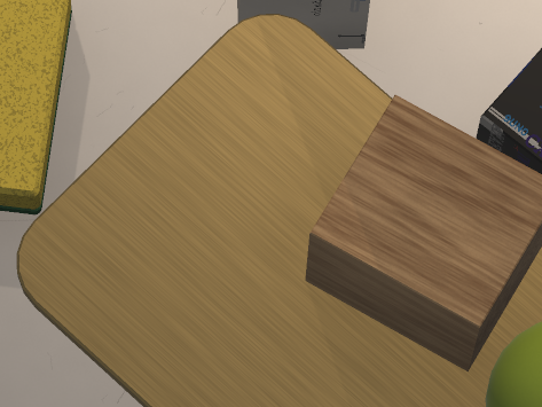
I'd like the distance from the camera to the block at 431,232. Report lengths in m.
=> Approx. 1.22 meters
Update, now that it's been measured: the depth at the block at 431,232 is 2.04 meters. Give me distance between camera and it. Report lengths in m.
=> 2.04 meters
